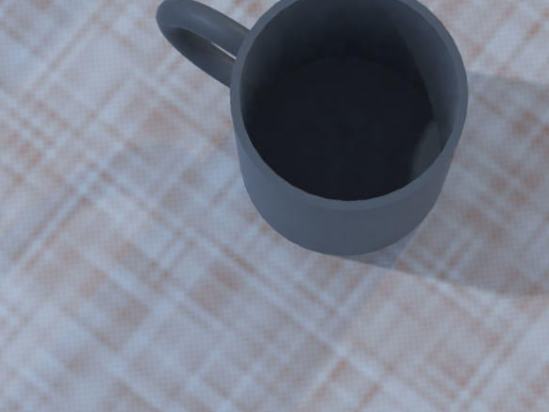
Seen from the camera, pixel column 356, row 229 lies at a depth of 615 mm.
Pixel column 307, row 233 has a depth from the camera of 634 mm.
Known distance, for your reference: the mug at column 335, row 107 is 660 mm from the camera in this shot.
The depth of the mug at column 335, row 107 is 660 mm.
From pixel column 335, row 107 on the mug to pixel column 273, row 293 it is 69 mm.
